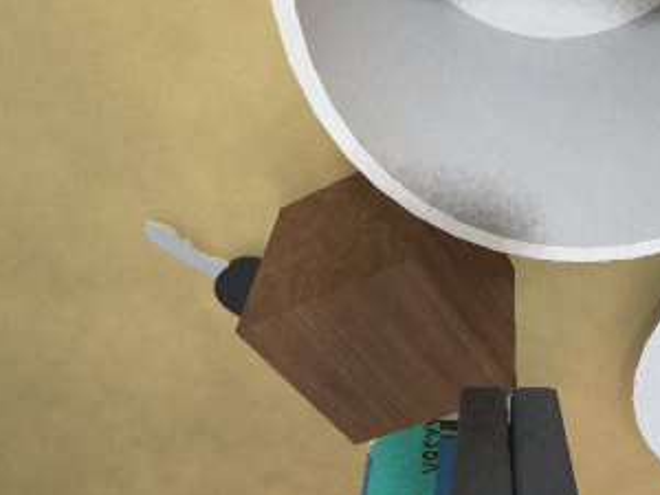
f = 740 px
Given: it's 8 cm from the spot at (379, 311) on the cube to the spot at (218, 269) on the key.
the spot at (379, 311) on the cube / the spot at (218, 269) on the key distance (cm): 8
